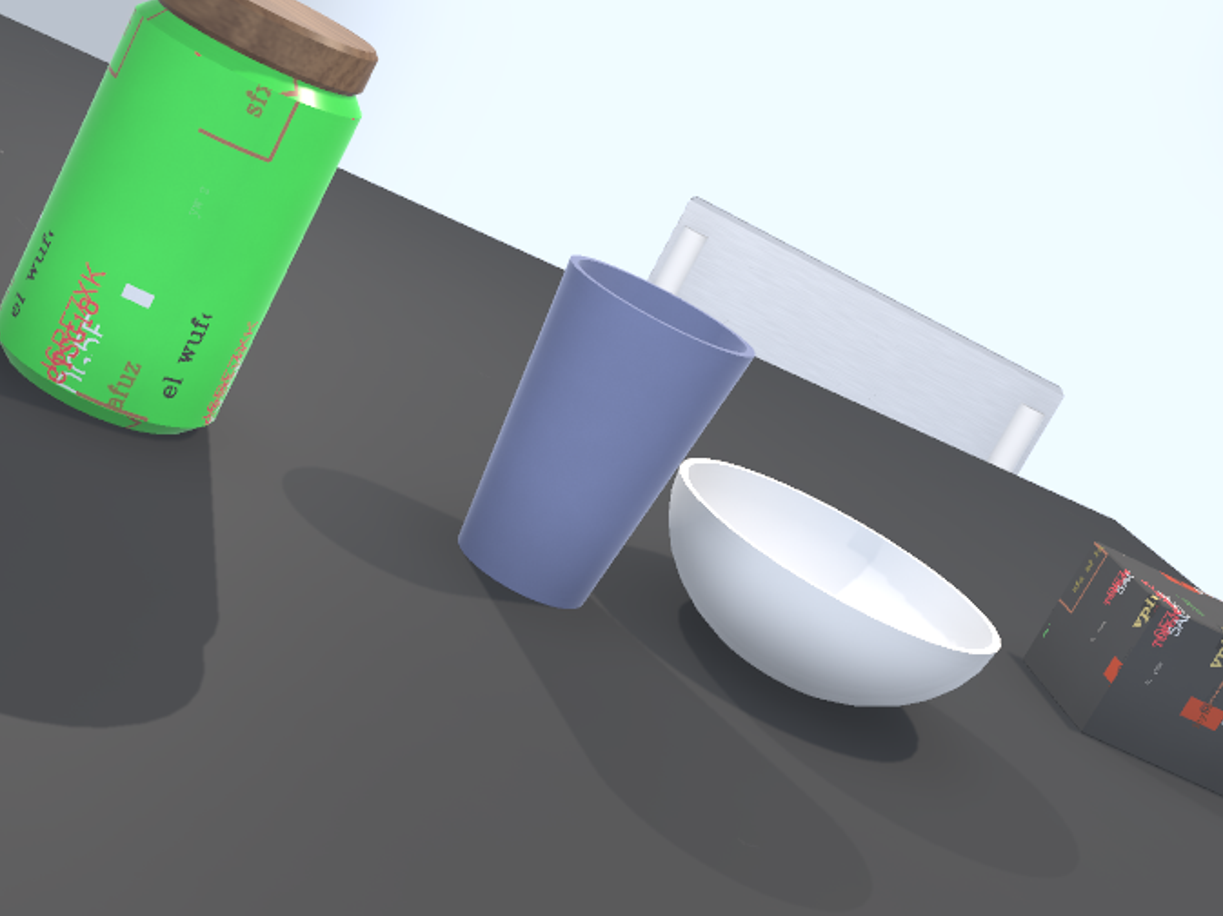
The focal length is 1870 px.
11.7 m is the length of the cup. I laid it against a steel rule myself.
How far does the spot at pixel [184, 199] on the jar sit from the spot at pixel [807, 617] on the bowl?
approximately 24.5cm
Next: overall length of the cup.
I think there's been a mix-up: it looks like 11.7cm, not 11.7 m.
